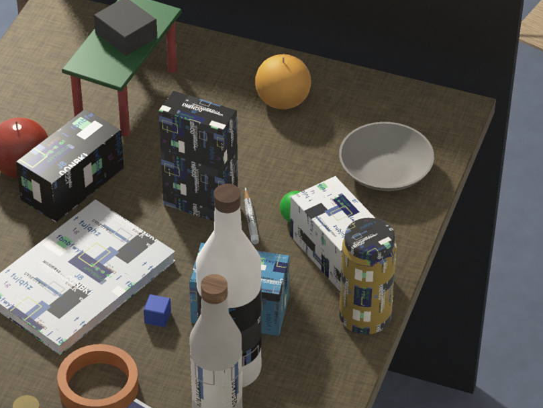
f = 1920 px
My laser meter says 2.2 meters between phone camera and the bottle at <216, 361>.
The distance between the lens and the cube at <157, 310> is 2.39 meters.
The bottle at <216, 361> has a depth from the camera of 2.2 meters.
